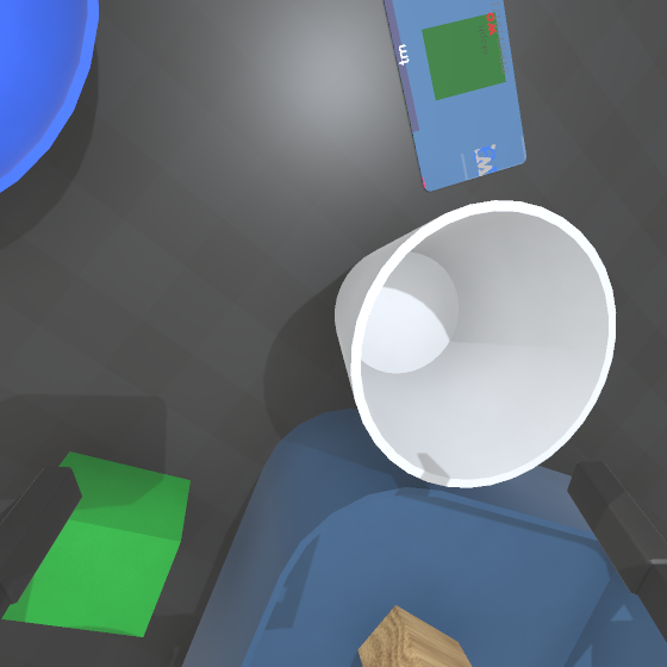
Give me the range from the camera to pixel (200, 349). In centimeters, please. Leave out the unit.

19.1

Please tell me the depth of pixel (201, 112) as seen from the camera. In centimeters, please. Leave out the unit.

17.1

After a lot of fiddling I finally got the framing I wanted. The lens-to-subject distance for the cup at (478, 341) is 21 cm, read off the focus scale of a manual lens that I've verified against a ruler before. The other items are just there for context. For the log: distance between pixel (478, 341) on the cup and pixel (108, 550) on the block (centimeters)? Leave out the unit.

18.1

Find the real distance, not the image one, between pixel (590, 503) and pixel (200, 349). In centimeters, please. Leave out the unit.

16.3

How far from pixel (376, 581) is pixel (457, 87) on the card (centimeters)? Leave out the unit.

26.5

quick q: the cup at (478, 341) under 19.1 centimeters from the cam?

no

